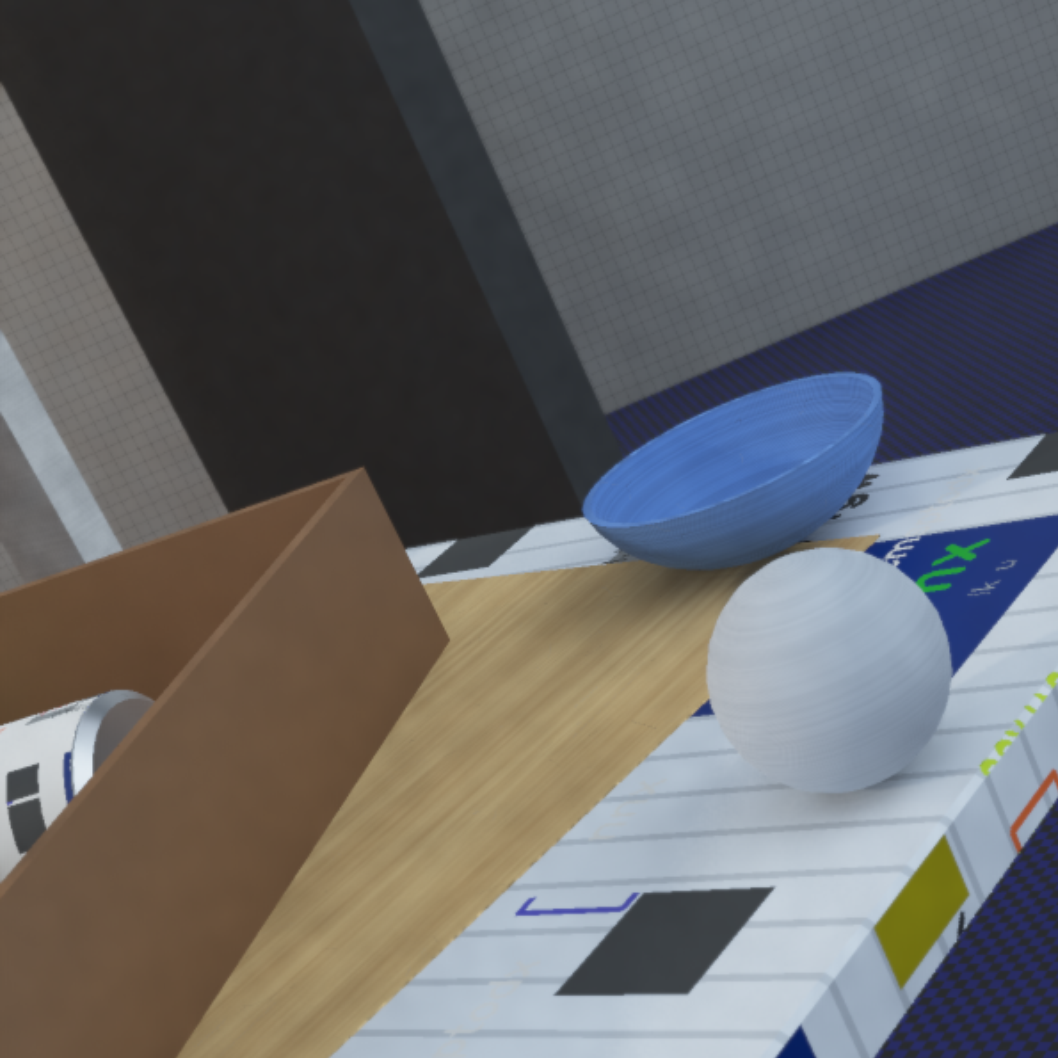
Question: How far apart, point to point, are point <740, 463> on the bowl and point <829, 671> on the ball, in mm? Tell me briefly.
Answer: It's about 304 millimeters.

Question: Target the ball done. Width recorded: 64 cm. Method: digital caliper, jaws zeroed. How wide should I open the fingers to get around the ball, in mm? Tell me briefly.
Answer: It looks closer to 64 millimeters, so I'd double-check that 64 cm.

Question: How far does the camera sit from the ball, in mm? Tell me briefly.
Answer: Approximately 609 millimeters.

